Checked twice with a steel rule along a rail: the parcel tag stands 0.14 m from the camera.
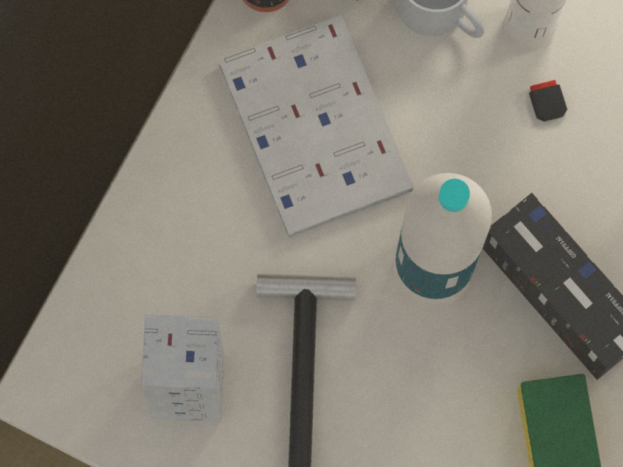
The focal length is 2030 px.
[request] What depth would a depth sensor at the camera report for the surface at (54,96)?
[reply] 2.48 m or so.
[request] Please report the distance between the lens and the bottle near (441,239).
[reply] The depth is 2.04 m.
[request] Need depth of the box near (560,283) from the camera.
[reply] It's roughly 2.22 m from the lens.
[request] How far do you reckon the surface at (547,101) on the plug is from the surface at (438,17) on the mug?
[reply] Roughly 0.16 m in a straight line.
